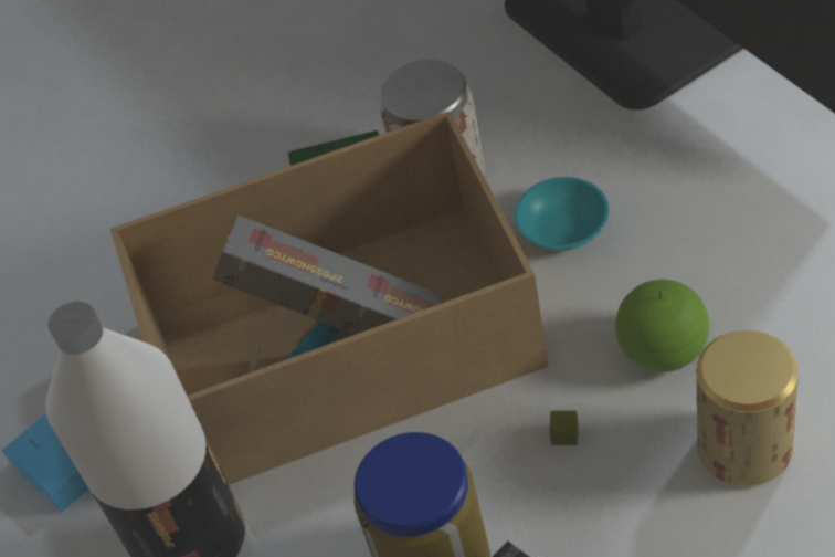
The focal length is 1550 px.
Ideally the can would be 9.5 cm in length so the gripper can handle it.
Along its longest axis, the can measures 12.3 cm.
